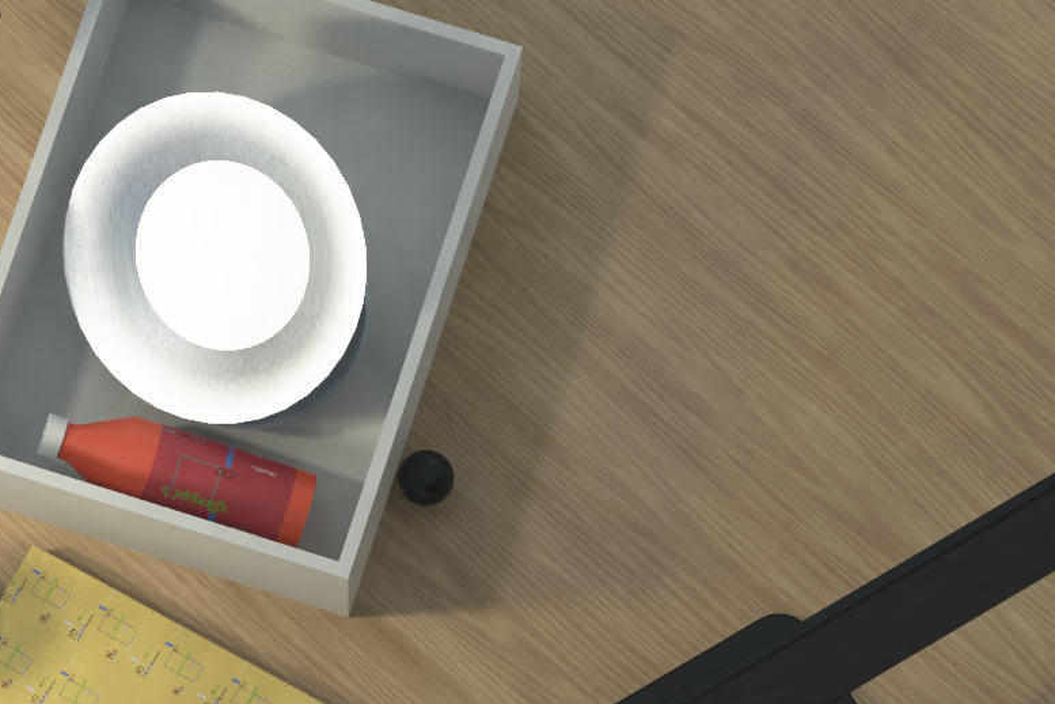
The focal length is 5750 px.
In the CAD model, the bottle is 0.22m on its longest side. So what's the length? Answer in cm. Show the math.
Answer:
Actual span = 22.0 cm (your figure)
There's nothing to calculate: the length is 22.0 cm.
